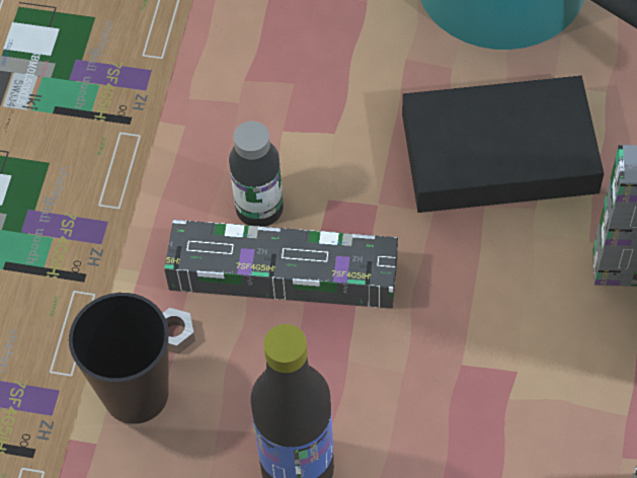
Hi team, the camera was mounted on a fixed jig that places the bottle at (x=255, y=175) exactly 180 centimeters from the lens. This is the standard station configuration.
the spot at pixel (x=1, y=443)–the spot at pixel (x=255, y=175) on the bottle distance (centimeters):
115
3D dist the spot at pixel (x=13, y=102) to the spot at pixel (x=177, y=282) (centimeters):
138
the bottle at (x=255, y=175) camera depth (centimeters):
180
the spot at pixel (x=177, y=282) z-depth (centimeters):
183
